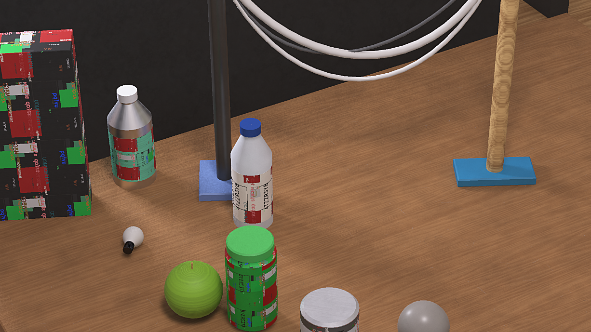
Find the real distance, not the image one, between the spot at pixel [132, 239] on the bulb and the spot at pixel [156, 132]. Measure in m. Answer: Approximately 0.48 metres.
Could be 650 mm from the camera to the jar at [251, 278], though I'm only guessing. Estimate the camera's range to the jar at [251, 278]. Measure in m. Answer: 1.8 metres or so.
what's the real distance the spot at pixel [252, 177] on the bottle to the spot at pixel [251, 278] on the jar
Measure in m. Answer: It comes to 0.22 metres.
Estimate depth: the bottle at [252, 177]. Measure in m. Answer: 1.98 metres.
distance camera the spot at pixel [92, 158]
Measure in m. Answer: Around 2.4 metres.
